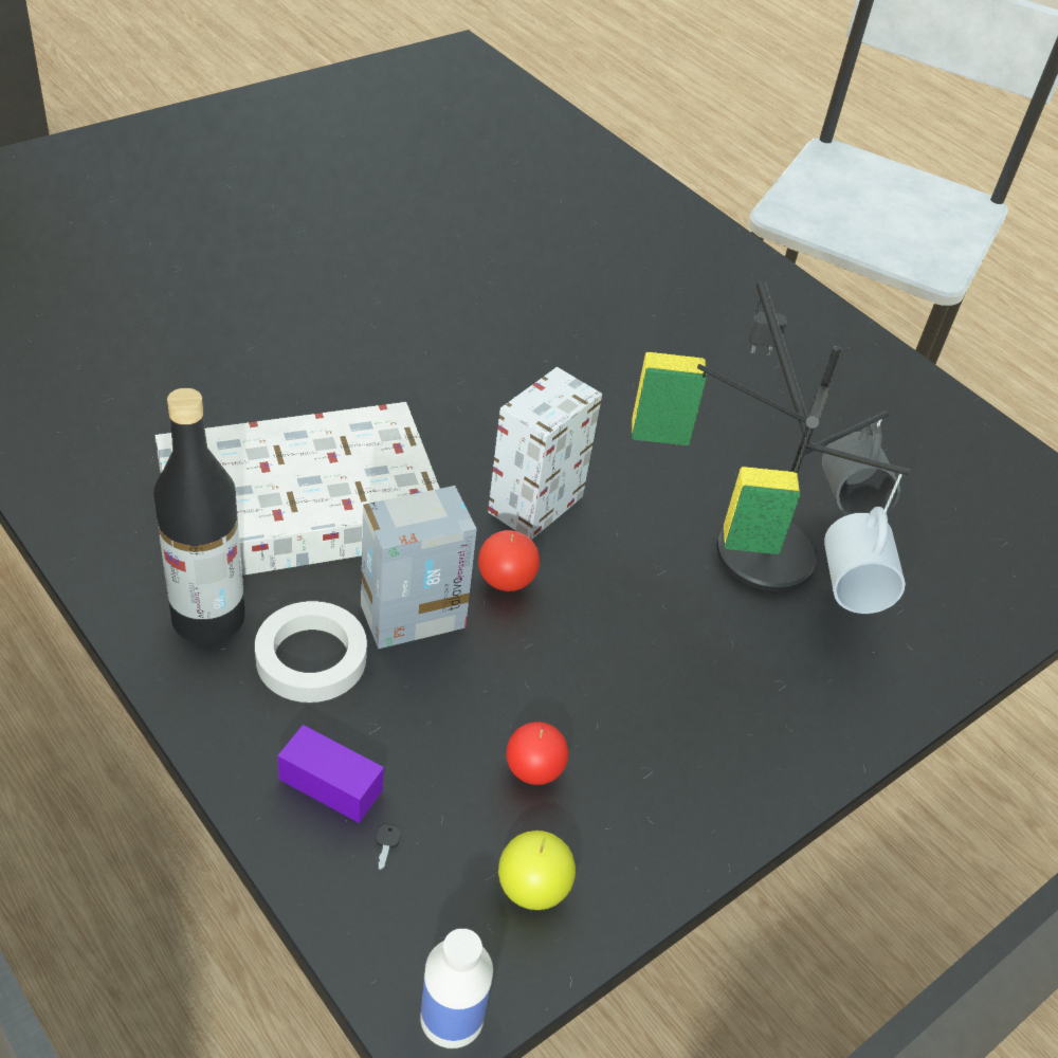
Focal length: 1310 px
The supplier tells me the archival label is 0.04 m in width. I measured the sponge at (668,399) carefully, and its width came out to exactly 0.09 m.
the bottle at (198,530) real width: 0.1 m
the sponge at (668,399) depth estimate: 1.87 m
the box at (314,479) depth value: 2.01 m
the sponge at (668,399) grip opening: 0.09 m
